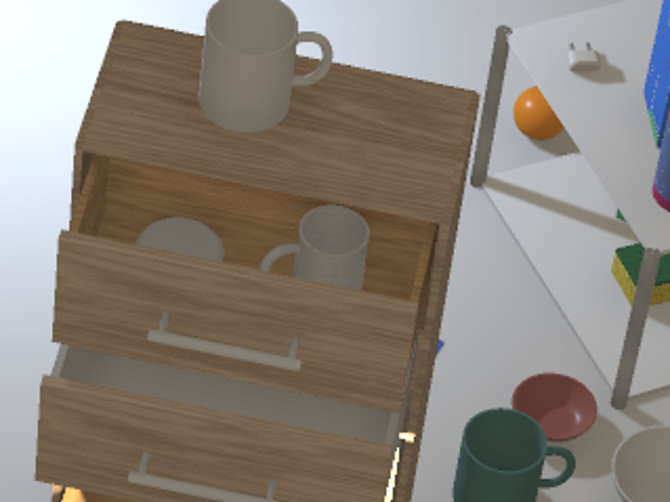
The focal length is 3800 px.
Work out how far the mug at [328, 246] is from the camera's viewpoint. approx. 12.1 feet
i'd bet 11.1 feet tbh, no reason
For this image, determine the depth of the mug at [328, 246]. approx. 12.1 feet
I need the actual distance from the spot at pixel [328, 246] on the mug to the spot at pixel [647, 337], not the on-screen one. approx. 2.5 feet
